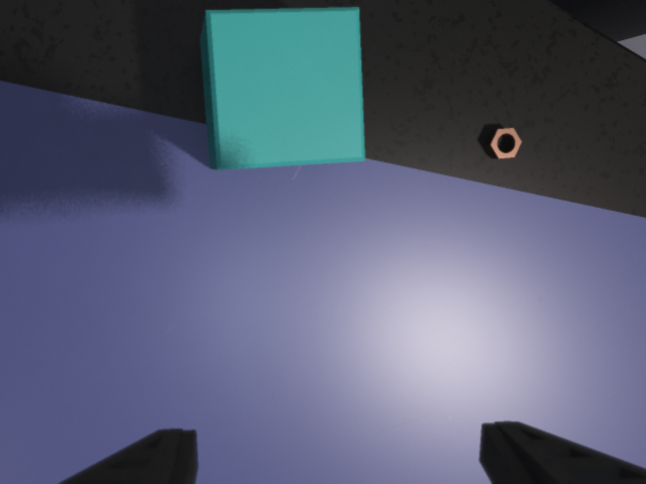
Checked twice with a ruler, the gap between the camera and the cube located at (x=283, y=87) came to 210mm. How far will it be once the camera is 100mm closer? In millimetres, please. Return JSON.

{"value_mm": 110}

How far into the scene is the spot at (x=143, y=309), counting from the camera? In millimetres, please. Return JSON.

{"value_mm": 260}

